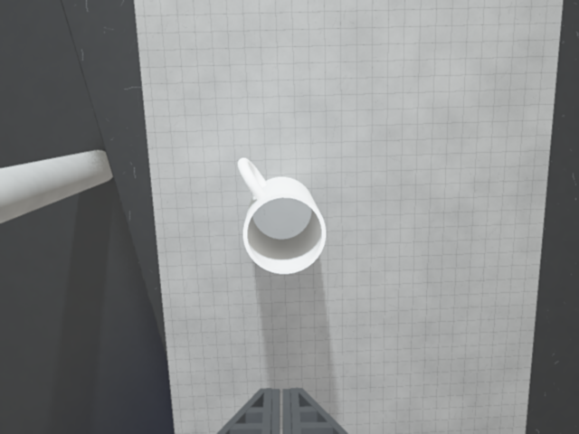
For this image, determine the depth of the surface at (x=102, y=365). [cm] 142.5 centimetres
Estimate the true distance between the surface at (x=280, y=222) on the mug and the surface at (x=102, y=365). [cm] 116.4 centimetres
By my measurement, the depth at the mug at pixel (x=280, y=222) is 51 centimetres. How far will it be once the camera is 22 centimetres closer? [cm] 29 centimetres
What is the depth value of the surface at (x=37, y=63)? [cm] 123.7 centimetres
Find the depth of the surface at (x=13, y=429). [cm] 146.1 centimetres
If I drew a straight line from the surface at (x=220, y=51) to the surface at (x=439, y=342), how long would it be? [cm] 41 centimetres
